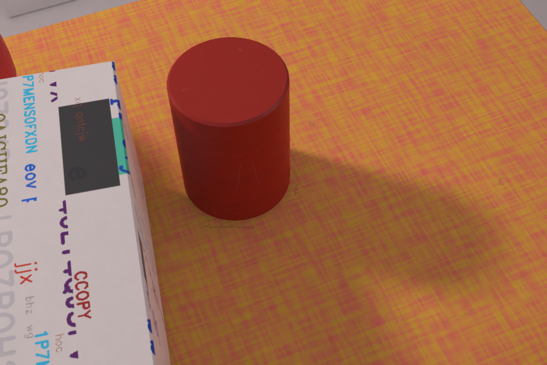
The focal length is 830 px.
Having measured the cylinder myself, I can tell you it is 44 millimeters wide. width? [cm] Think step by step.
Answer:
Actual size ≈ 4.4 cm (as stated)
There's nothing to calculate: the width is 4.4 cm.
